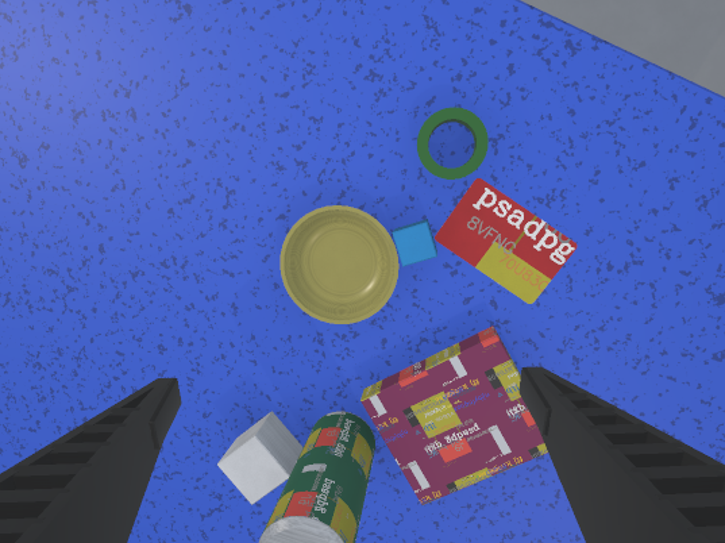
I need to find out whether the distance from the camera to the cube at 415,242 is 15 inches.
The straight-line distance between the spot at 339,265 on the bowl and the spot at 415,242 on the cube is 2.5 inches.
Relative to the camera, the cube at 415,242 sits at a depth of 13.5 inches.
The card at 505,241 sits 14.1 inches from the camera.
